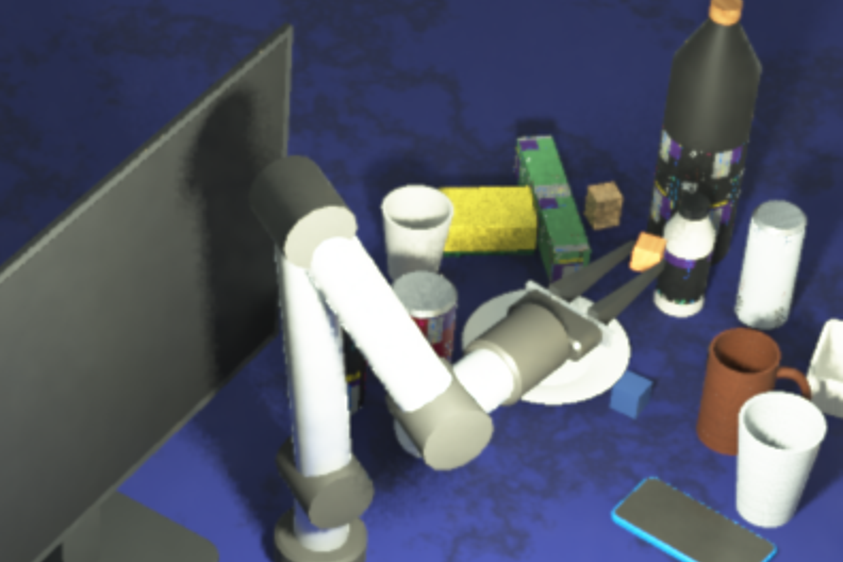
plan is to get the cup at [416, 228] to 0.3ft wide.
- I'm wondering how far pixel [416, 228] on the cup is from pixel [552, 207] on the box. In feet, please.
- 0.5ft
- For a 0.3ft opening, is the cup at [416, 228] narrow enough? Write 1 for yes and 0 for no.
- 1
